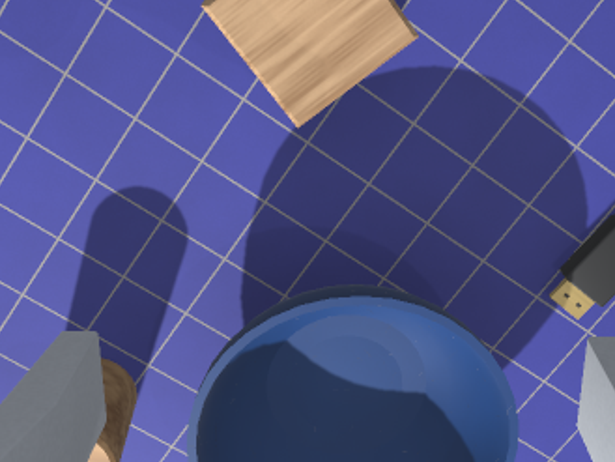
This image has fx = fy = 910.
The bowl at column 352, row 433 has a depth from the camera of 34 cm.
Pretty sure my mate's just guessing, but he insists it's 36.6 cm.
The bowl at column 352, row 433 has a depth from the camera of 34 cm.
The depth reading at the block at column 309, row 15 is 24.7 cm.
